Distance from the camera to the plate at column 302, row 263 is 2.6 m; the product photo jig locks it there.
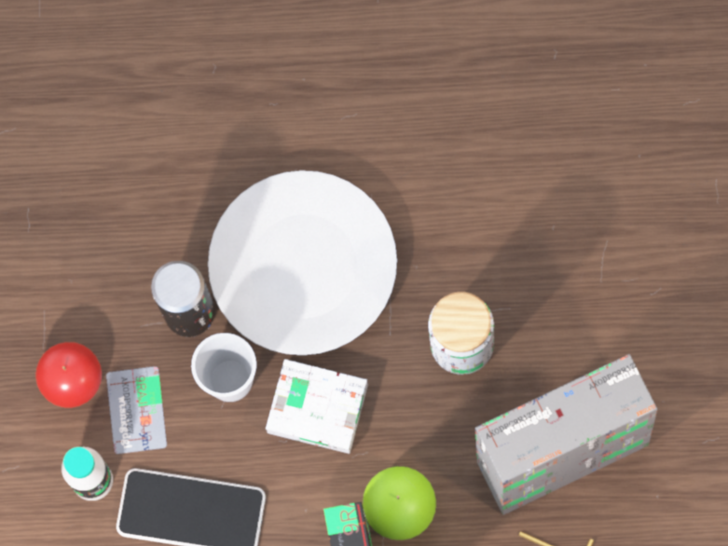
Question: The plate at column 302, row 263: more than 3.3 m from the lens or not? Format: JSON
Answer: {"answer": false}

